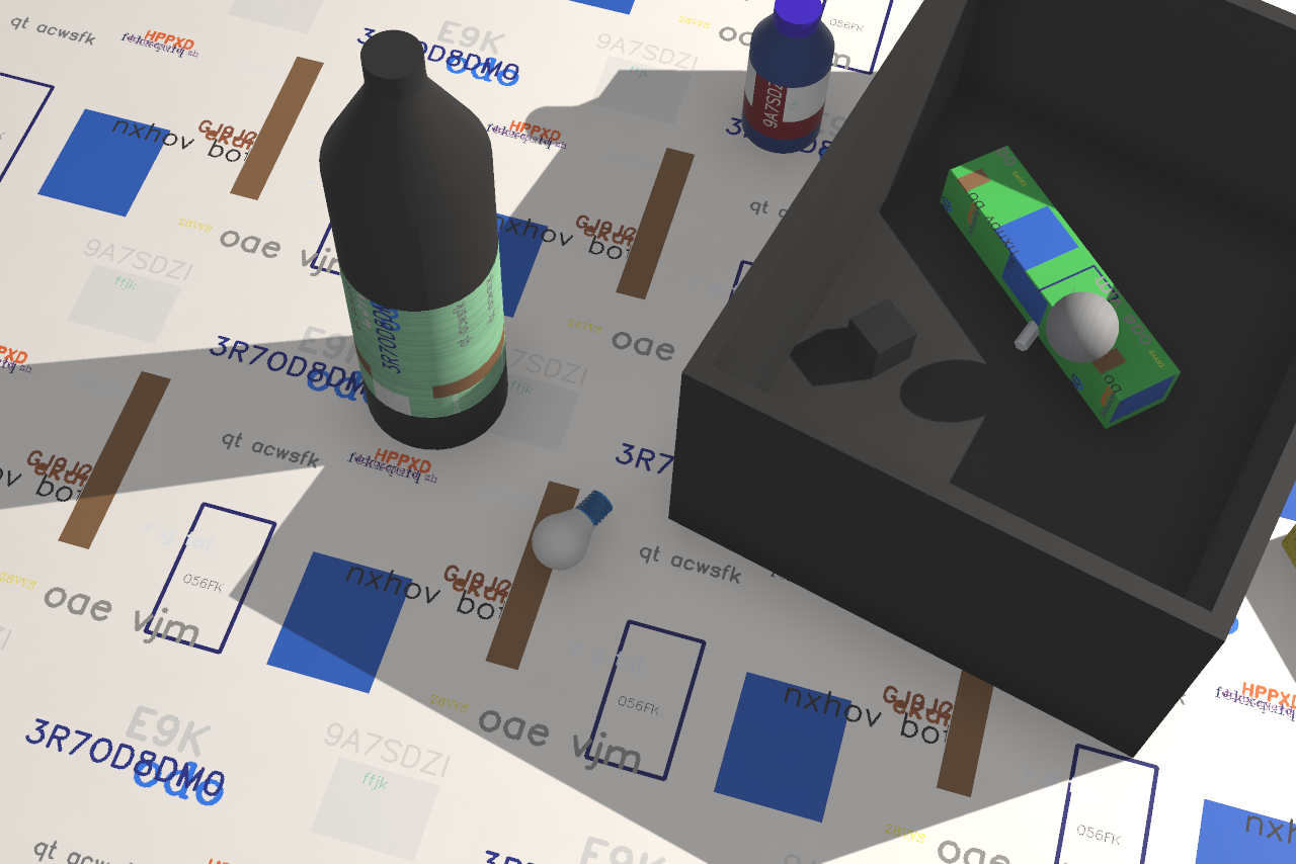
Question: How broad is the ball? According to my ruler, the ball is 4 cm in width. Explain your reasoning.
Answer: Physical size ≈ 4.0 cm (from the question)
There's nothing to calculate: the width is 4.0 cm.
